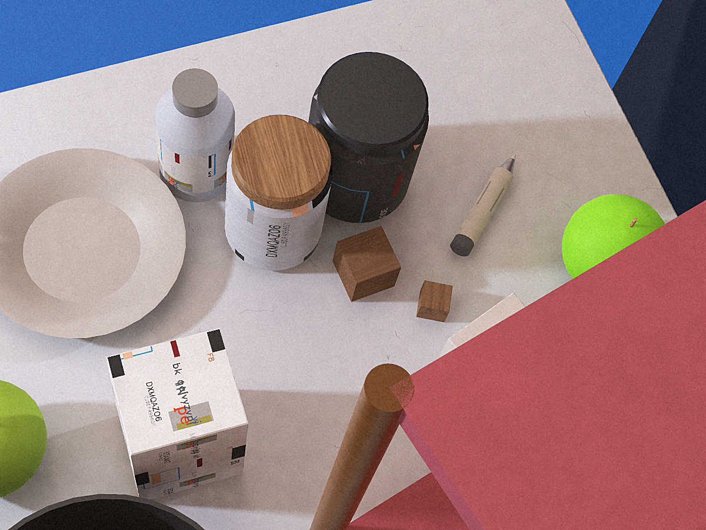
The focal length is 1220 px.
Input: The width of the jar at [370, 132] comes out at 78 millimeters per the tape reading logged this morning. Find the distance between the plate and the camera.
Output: 959 millimeters from the camera.
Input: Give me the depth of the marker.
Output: The camera is 996 millimeters from the marker.
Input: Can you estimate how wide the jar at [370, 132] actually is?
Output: 78 millimeters
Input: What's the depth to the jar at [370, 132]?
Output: It's 887 millimeters away.
